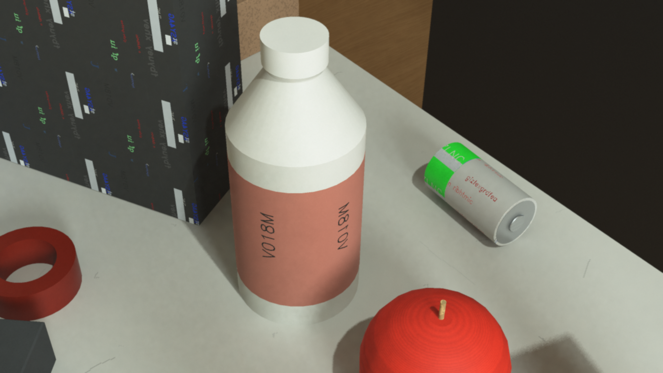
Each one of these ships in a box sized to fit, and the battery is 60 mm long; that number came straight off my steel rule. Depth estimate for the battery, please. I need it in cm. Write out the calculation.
True size ≈ 6.0 cm (your figure)
Endpoints: (432, 157), (525, 229)
Apparent size = √((525 - 432)² + (229 - 157)²) = 118 px
Focal length ≈ 870 px
Depth = focal length · true size / apparent size = 870 · 6.0 / 118 = 44.2 cm
